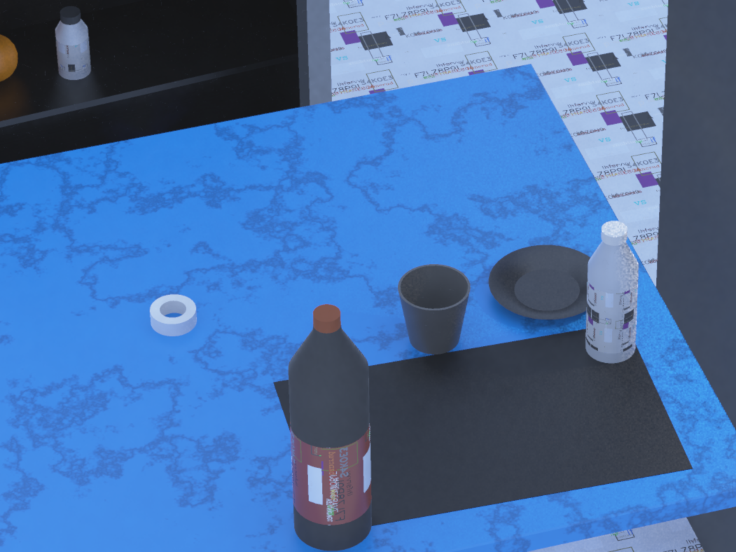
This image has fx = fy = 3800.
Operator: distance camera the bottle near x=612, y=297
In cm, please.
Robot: The bottle near x=612, y=297 sits about 442 centimeters away.
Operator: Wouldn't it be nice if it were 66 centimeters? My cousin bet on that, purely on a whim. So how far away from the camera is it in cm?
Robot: About 442 centimeters from the camera.
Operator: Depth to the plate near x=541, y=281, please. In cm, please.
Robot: It's roughly 460 centimeters from the lens.
